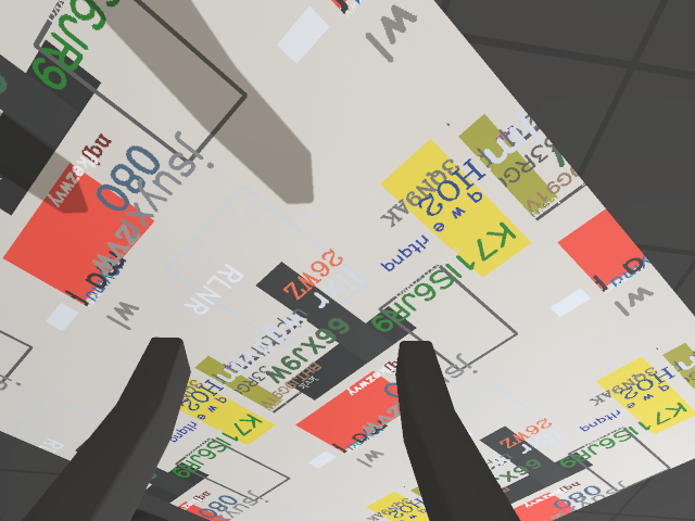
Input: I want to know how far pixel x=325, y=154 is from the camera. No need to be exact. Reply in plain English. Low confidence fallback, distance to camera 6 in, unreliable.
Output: 5 in or so.
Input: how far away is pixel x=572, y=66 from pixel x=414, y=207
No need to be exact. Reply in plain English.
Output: 2 in or so.
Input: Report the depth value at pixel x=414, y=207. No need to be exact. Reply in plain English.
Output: About 5 in.
